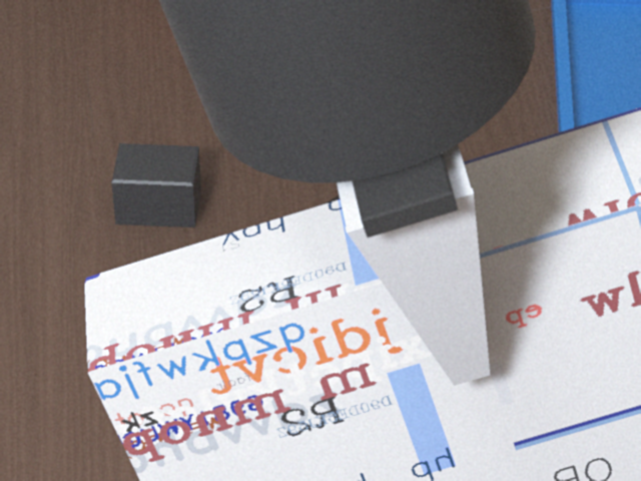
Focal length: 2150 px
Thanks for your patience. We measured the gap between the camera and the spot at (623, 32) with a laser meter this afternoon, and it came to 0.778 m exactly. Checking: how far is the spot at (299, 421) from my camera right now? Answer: Depth: 0.407 m.
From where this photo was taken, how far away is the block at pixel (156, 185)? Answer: 0.693 m.
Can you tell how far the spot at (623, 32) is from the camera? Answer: The camera is 0.778 m from the spot at (623, 32).
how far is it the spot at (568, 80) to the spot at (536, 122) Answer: I get 0.019 m.
